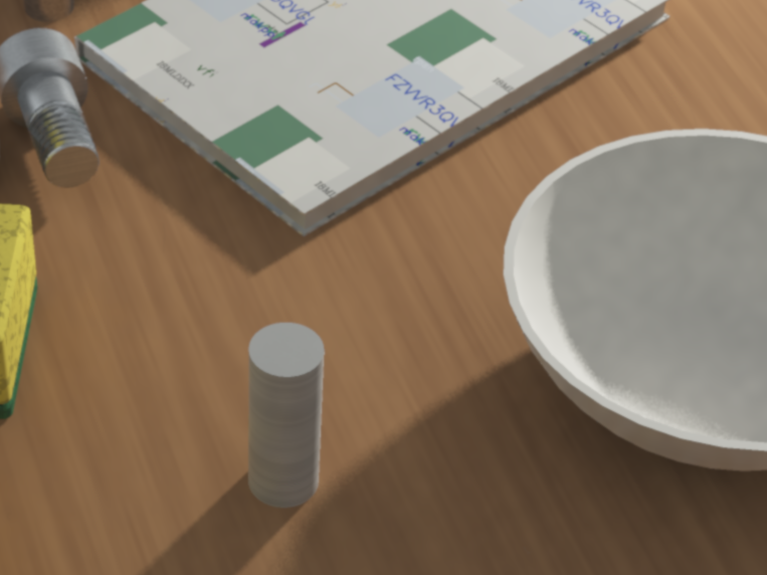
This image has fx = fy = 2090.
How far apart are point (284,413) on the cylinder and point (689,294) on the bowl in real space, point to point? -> 162 mm
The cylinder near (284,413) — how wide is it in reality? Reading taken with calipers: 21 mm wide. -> 21 mm
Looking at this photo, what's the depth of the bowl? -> 686 mm
